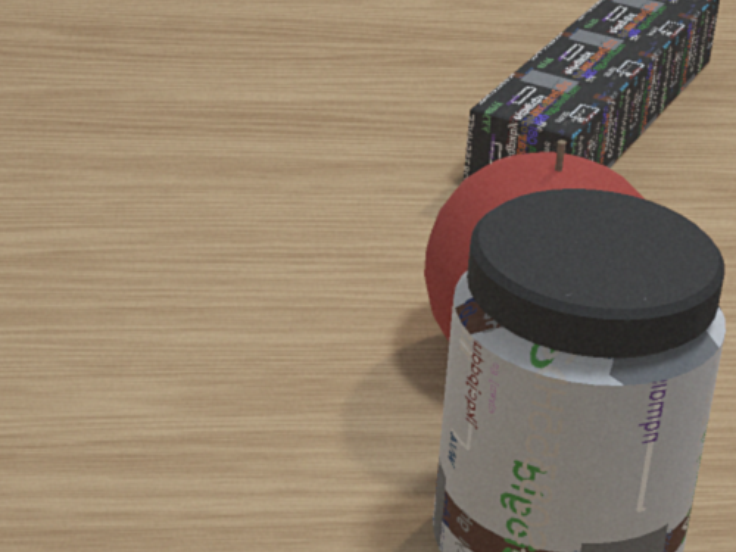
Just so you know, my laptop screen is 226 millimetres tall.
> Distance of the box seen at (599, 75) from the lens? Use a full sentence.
The box seen at (599, 75) sits 727 millimetres from the camera.
